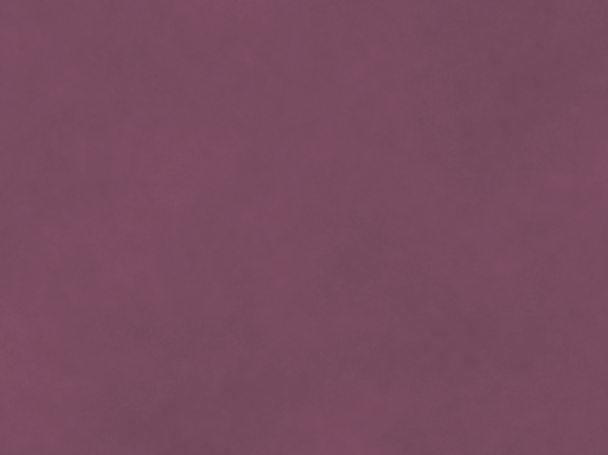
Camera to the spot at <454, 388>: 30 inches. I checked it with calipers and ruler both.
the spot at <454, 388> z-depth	30 inches.
